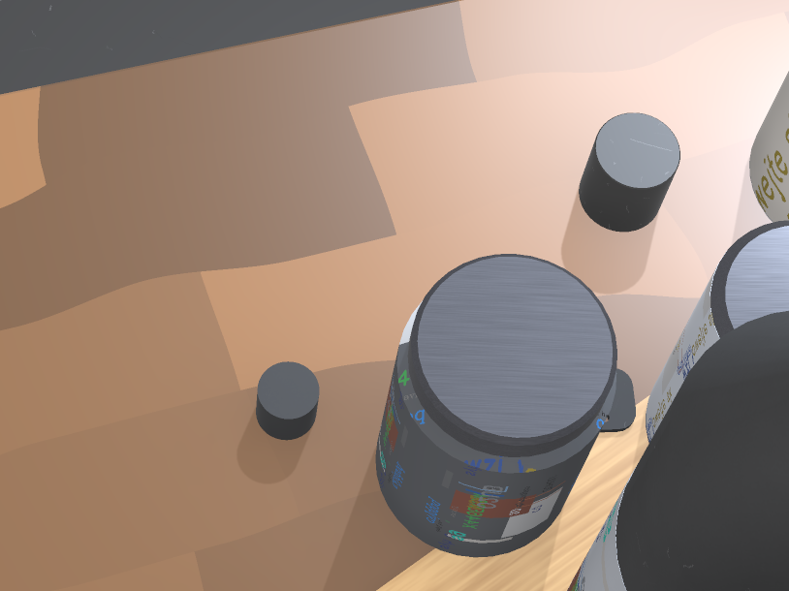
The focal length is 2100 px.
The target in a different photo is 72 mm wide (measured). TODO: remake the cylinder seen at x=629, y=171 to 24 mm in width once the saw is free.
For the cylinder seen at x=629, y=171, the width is 33 mm.
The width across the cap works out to 22 mm.
